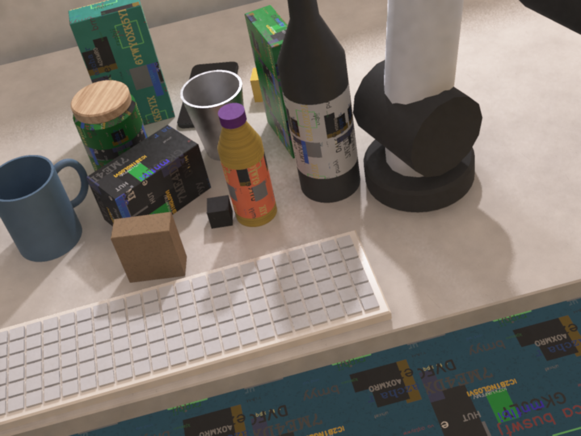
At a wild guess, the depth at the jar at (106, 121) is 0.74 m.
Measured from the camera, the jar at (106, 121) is 1.01 m away.
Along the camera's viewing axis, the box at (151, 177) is 0.97 m out.
